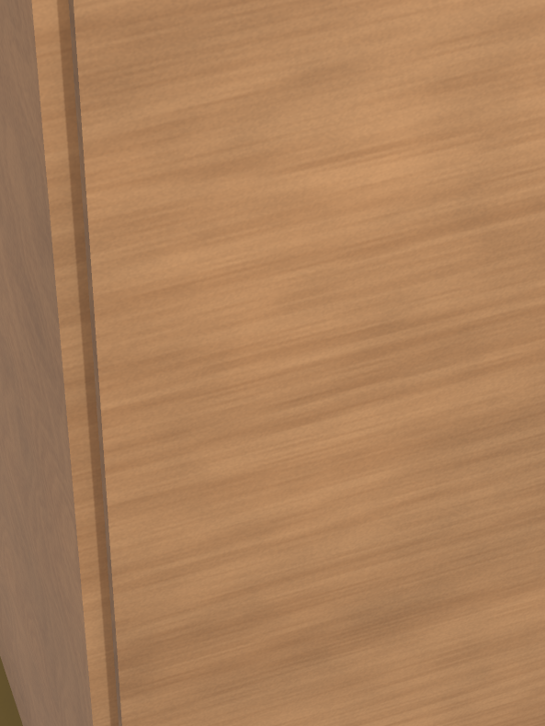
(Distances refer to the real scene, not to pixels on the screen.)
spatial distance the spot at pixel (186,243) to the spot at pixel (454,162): 5.5 centimeters.
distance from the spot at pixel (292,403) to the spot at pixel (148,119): 9.7 centimeters.
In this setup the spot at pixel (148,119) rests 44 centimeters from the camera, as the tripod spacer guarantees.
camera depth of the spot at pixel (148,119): 44 centimeters.
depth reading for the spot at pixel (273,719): 61.3 centimeters.
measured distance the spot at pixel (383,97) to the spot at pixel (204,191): 3.8 centimeters.
